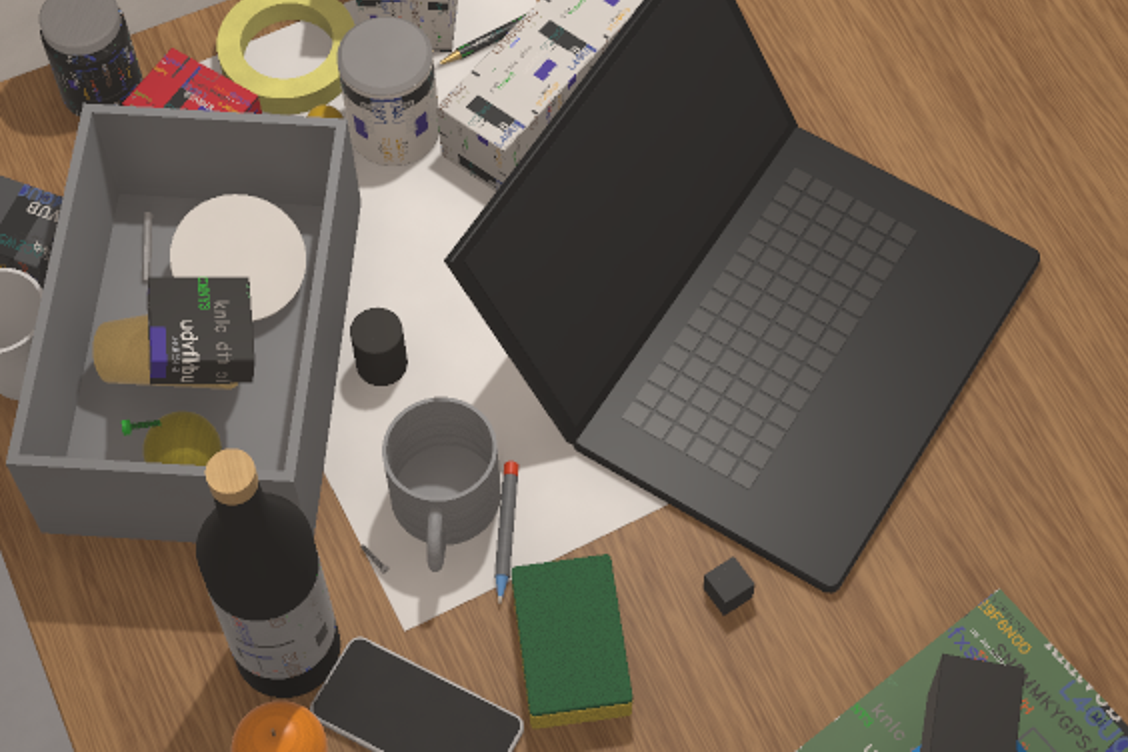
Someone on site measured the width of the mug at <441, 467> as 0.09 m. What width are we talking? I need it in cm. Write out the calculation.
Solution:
Actual size: about 9.0 cm (as stated)
Answer: 9.0 cm
